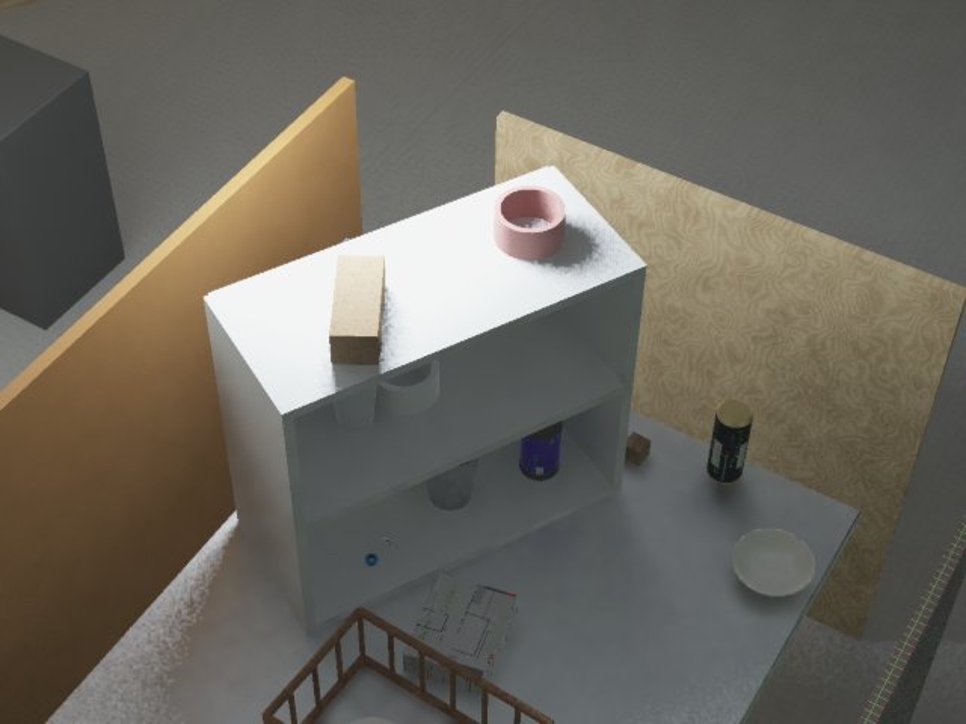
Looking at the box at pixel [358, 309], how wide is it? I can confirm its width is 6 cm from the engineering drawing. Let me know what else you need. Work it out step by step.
Actual size = 6.0 cm, as given
Answer: 6.0 cm
